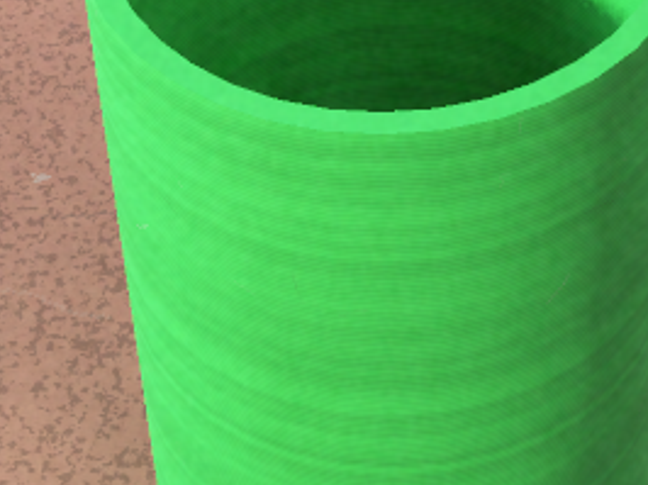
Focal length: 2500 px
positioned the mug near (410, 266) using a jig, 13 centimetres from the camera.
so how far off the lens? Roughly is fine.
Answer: 13 centimetres.
